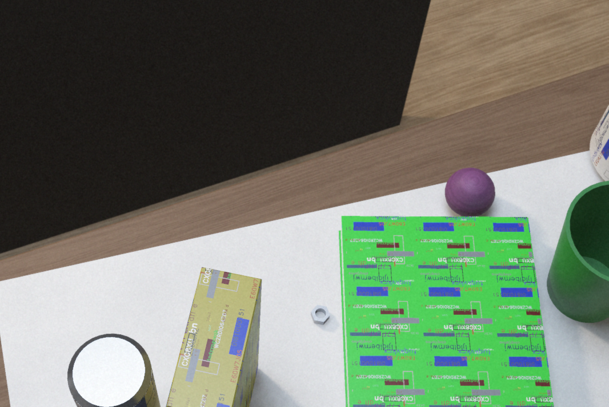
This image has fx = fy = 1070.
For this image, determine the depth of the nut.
32.5in

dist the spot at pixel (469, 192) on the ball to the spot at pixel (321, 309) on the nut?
5.8in

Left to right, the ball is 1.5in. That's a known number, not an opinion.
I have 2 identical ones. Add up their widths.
3in

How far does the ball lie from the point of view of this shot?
32.5in

